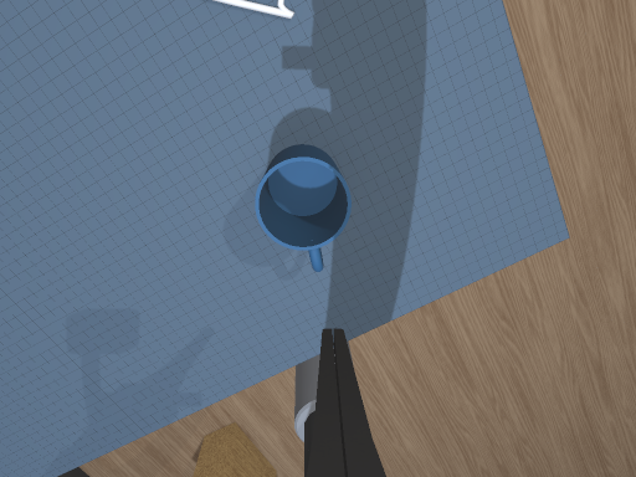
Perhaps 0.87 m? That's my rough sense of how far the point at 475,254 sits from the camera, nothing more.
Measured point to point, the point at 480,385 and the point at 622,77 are 1.267 m apart.
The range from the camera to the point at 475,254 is 0.395 m.
